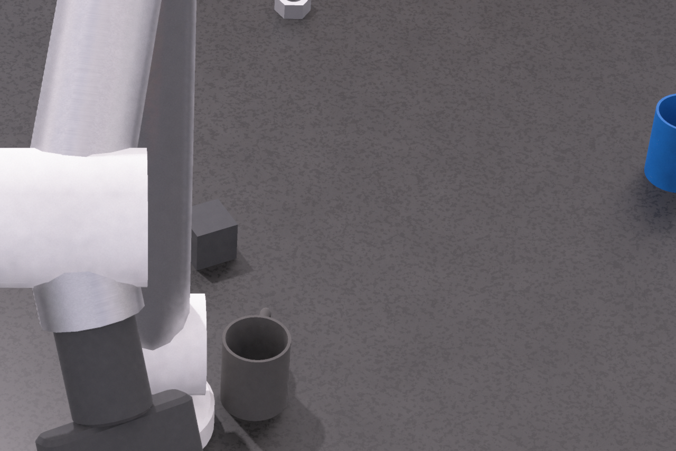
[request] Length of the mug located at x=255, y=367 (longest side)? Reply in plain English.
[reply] Around 10 centimeters long.
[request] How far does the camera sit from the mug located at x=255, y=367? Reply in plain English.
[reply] 203 centimeters from the camera.
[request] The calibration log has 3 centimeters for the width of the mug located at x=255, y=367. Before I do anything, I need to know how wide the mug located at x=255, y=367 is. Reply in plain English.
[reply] That's given as 3 centimeters.
